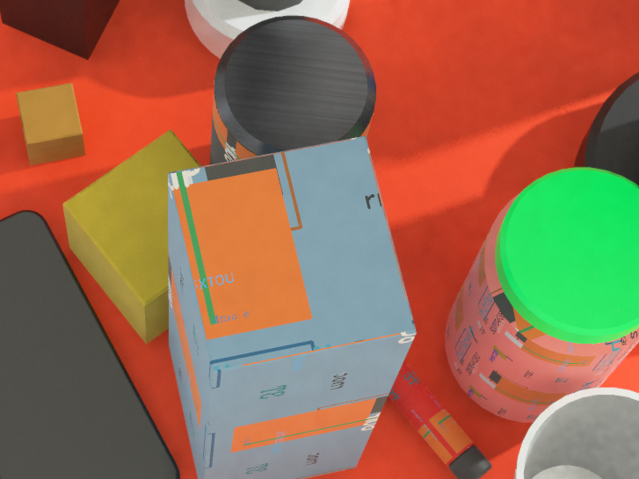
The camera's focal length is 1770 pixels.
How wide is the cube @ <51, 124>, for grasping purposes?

Around 26 mm.

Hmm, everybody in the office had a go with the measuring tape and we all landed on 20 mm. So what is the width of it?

20 mm.

